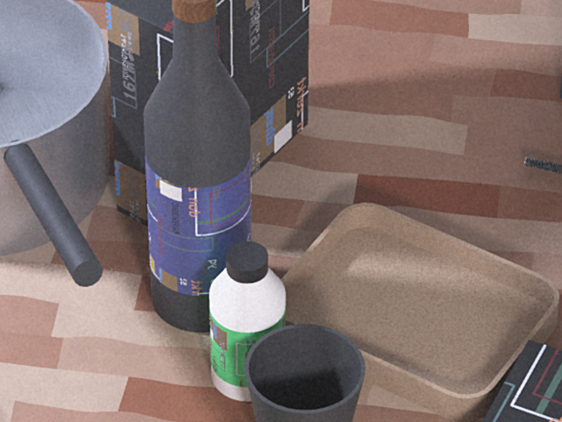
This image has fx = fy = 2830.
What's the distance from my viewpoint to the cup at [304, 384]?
Approximately 2.03 m

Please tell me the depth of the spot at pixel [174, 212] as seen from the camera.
Approximately 2.03 m

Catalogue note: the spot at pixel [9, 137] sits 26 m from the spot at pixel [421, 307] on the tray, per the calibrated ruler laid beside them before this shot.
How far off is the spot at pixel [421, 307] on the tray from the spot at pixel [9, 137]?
That 26 m doesn't fit this picture. I'd estimate 0.37 m.

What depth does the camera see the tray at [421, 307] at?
Approximately 2.13 m

